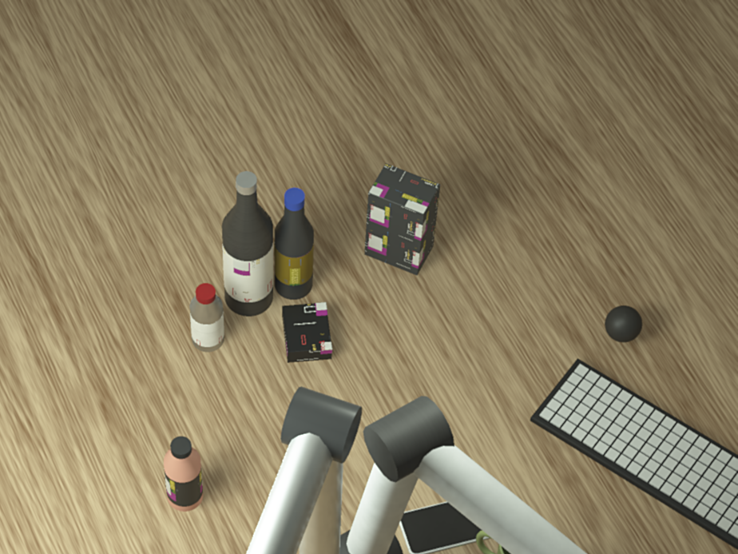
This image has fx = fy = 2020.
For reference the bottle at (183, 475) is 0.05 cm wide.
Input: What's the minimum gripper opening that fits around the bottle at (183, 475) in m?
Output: That 0.05 cm doesn't fit this picture. I'd estimate 0.05 m.
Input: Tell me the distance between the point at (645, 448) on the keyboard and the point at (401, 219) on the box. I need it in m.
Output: 0.5 m
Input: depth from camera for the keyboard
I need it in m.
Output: 2.98 m
